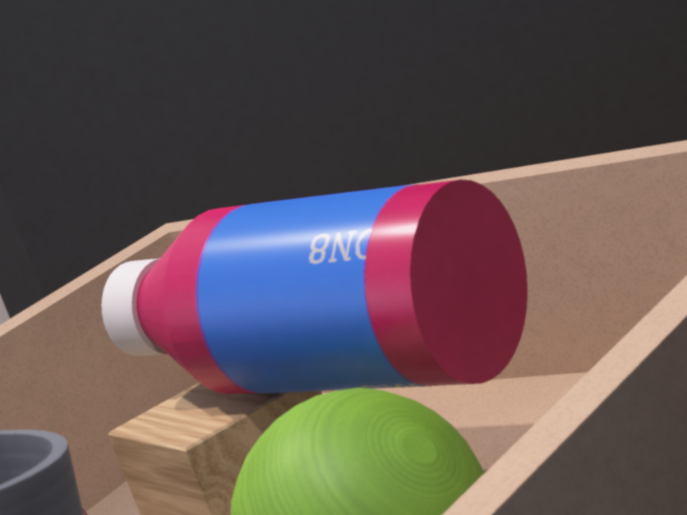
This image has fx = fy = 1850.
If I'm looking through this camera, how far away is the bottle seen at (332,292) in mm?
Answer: 501 mm, roughly.
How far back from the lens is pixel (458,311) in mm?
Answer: Depth: 501 mm.
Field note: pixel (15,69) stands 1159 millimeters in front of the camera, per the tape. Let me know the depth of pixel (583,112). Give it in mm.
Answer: Depth: 969 mm.
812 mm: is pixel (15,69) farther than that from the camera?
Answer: Yep
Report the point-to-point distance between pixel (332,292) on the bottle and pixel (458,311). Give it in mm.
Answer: It comes to 35 mm.
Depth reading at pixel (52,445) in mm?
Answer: It's 378 mm away.
